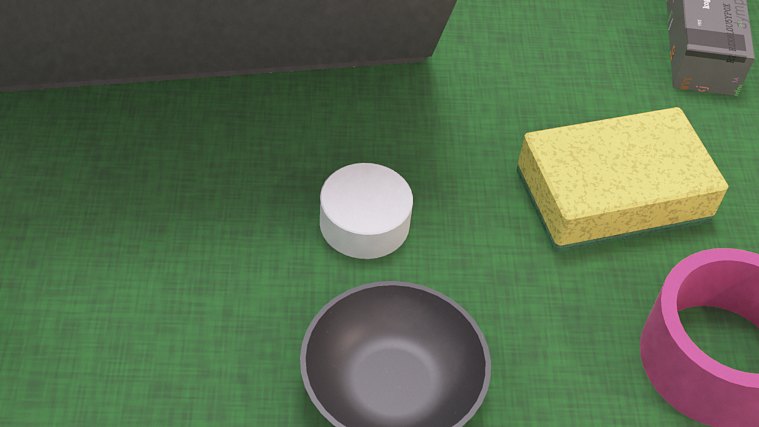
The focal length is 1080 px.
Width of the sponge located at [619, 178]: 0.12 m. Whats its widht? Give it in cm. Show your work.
True size ≈ 12.0 cm (from the question)
There's nothing to calculate: the width is 12.0 cm.
